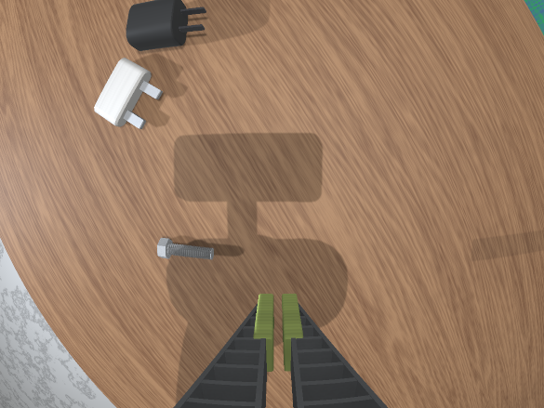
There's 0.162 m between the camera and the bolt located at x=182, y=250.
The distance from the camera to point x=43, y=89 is 0.16 m.
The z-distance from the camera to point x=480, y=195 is 0.155 m.
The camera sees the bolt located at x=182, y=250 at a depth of 0.162 m.
